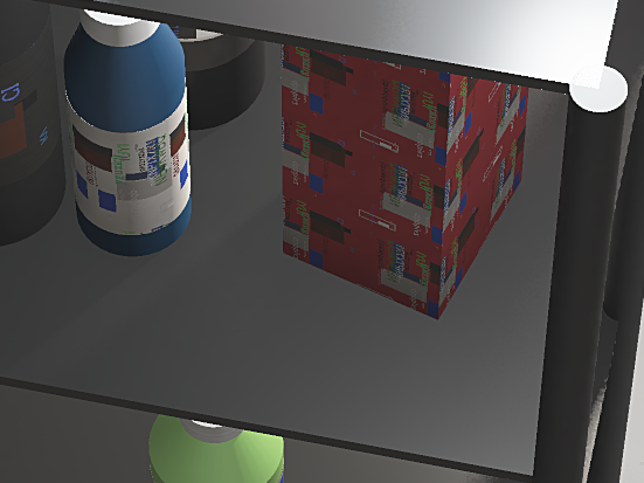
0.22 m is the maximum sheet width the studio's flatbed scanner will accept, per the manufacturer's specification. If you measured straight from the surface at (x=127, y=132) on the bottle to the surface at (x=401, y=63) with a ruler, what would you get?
Roughly 0.21 m
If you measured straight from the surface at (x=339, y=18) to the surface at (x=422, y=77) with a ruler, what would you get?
Roughly 0.11 m
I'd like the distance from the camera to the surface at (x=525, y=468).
Roughly 1.45 m
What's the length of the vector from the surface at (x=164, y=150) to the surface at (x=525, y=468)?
Roughly 0.18 m
